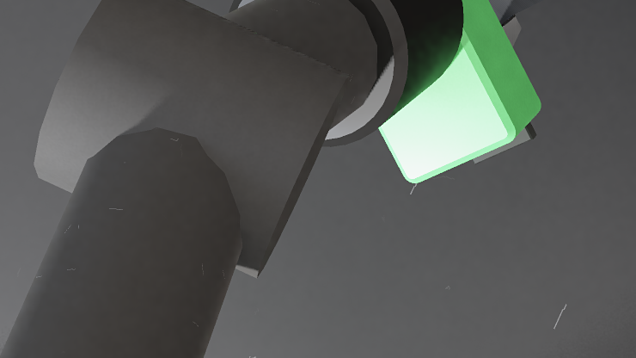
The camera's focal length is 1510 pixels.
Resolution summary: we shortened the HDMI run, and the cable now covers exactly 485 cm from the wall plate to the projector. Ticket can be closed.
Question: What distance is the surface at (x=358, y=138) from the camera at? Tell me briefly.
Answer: Close to 42 cm.

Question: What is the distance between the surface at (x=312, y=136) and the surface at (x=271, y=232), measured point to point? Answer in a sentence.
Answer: It comes to 2.3 cm.

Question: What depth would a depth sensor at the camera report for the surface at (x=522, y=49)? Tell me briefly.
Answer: Close to 79.7 cm.

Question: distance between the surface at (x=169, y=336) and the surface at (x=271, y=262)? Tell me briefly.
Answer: Around 48.4 cm, point to point.

